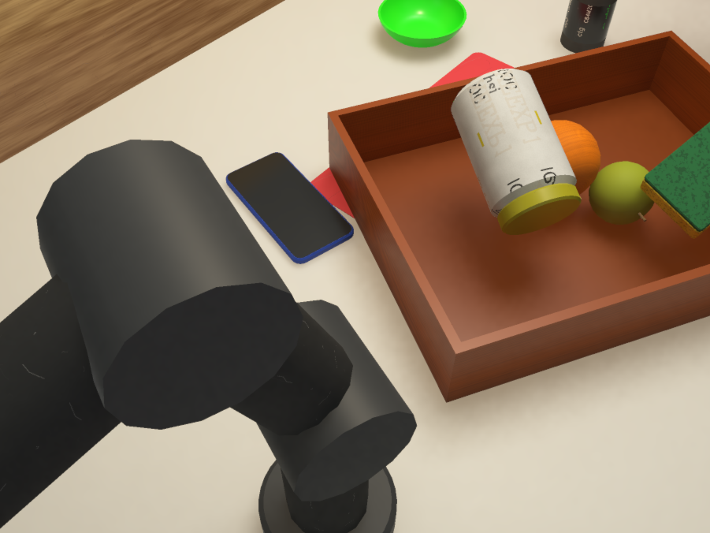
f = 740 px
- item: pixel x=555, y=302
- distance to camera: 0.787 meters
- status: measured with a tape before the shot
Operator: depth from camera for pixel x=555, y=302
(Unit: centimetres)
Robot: 78.7 cm
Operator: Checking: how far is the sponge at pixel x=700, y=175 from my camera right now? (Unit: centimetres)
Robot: 76 cm
